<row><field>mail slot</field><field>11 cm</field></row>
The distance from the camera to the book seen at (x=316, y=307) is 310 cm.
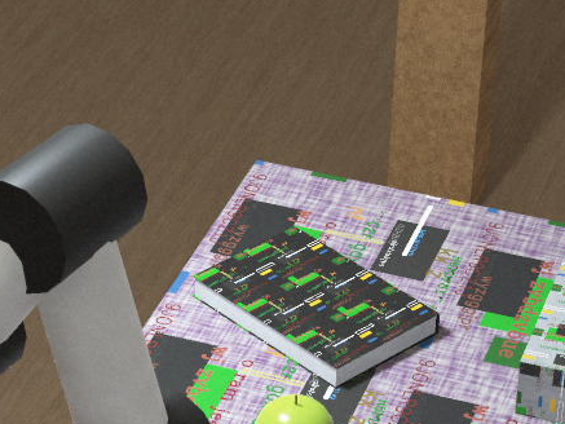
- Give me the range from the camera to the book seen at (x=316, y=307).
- 310 cm.
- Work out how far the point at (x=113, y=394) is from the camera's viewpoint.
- 255 cm.
